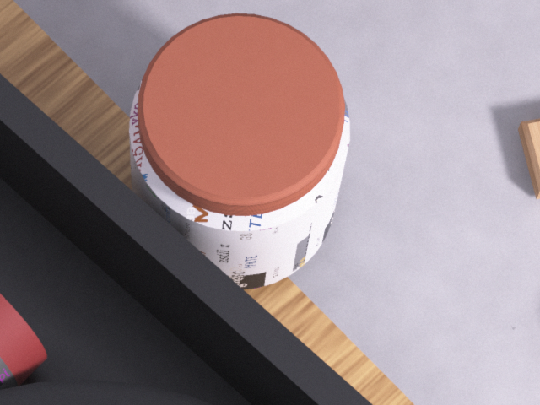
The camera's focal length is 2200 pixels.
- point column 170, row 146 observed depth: 76 centimetres
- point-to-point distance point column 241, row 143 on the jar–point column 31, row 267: 12.1 centimetres
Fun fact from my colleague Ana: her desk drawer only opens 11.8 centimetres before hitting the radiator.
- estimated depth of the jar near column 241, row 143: 76.1 centimetres
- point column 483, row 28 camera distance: 88.5 centimetres
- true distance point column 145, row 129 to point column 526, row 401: 18.7 centimetres
